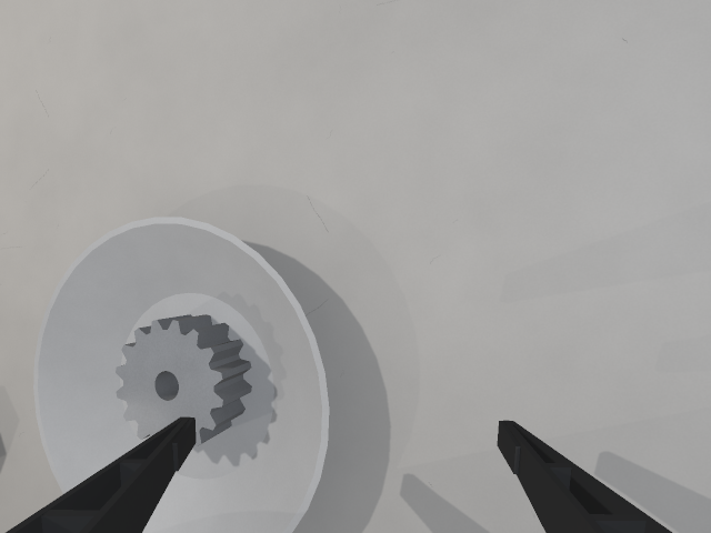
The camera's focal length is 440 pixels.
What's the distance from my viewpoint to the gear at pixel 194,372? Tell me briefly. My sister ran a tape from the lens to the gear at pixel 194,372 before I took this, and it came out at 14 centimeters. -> According to the information above, 14 centimeters.
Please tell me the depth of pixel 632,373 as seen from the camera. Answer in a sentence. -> The camera is 11.8 centimeters from pixel 632,373.
